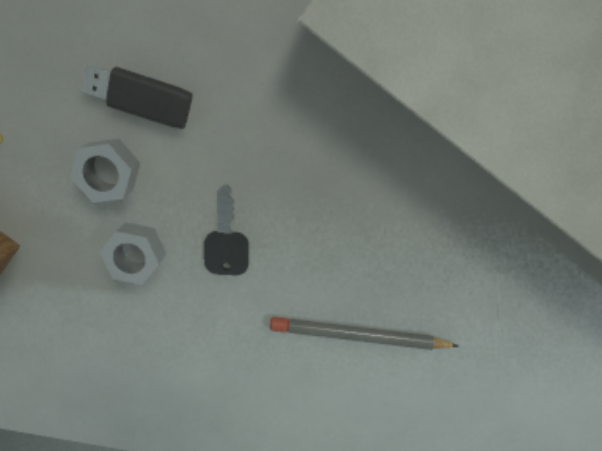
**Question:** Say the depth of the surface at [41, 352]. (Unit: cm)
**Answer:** 28.8 centimetres

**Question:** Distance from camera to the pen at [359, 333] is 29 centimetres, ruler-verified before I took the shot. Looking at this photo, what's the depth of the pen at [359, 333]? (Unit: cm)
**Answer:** 29 centimetres

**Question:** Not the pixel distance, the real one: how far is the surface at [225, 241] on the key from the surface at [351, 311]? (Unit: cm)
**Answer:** 8.1 centimetres

